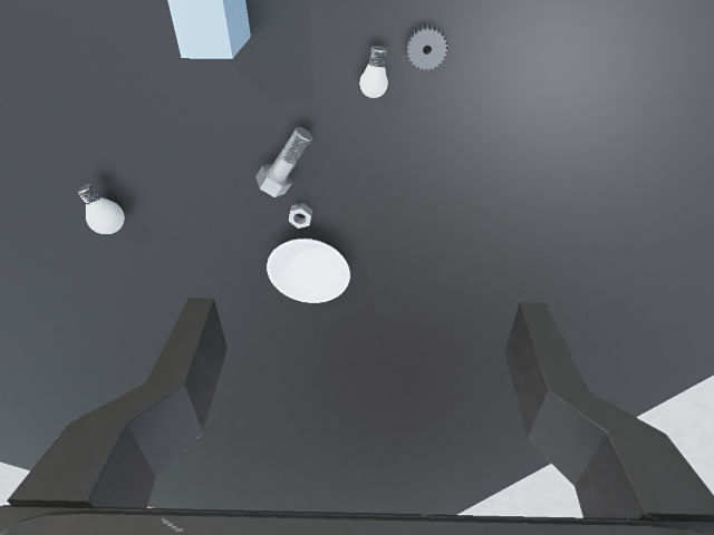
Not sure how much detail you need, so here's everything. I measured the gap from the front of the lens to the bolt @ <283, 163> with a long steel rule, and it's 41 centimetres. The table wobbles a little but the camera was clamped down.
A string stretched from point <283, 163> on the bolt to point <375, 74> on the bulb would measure 10 centimetres.
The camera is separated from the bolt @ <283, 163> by 41 centimetres.
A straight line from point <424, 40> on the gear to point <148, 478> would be 33 centimetres long.
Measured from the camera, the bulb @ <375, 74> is 36 centimetres away.
